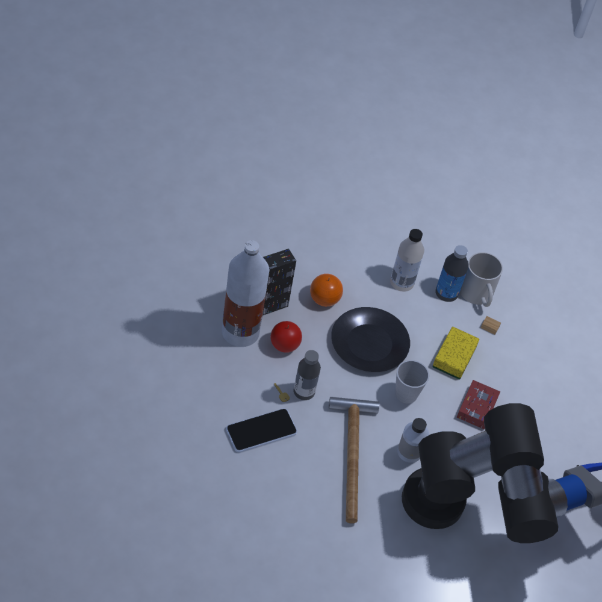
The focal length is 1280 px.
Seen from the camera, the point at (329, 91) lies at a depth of 11.4 ft.
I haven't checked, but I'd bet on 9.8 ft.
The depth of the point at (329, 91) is 11.4 ft.
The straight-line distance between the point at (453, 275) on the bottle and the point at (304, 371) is 1.5 ft.
